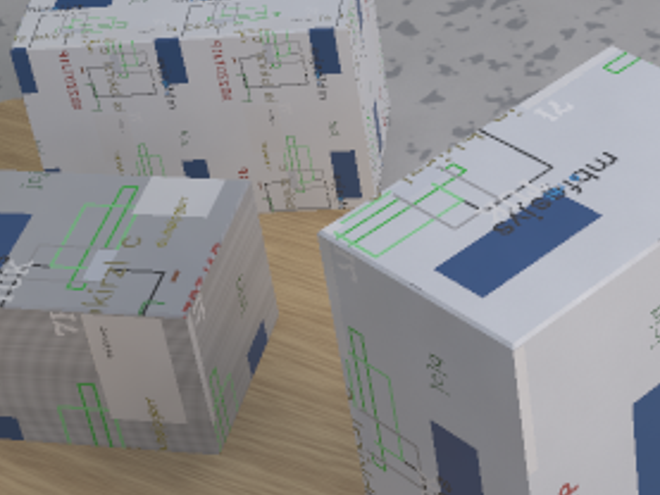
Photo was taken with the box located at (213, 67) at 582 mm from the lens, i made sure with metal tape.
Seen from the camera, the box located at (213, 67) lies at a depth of 582 mm.
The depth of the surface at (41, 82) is 591 mm.
